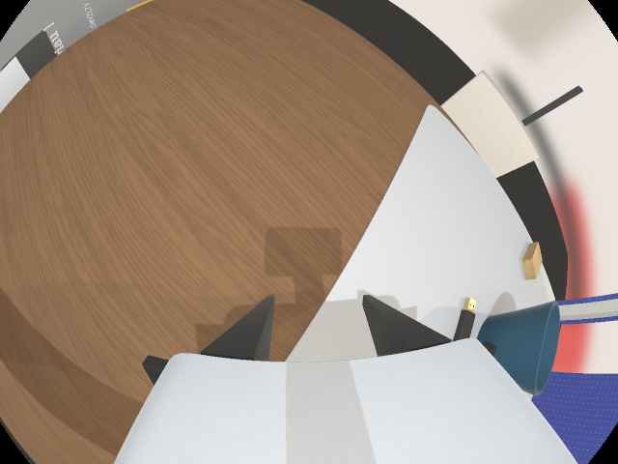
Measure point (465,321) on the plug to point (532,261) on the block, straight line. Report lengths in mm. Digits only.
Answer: 188
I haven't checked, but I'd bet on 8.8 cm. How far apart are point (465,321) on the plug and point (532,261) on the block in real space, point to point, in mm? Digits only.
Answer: 188
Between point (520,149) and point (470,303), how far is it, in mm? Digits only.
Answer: 1803
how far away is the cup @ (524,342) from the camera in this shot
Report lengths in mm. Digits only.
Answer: 104
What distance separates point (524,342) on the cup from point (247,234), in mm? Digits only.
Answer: 223
